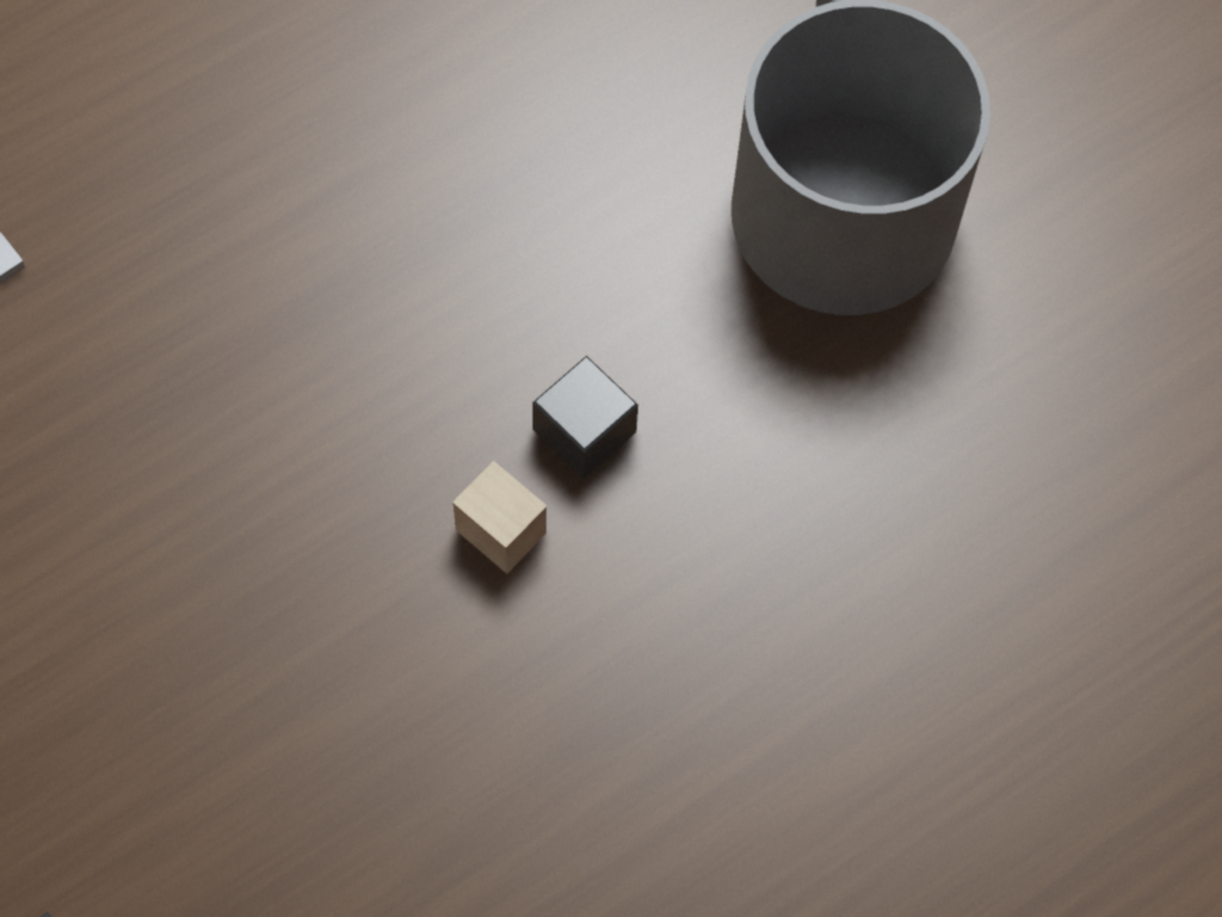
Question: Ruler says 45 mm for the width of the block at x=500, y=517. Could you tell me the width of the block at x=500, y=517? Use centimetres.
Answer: 4.5 cm

